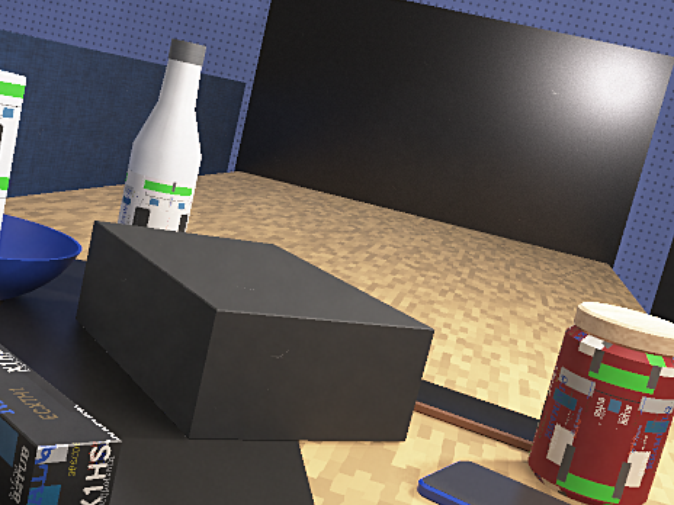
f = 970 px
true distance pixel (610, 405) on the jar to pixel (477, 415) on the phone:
0.143 meters.
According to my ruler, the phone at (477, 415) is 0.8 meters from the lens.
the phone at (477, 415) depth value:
0.8 meters.
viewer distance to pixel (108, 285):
0.763 meters.
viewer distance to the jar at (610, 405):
0.666 meters.
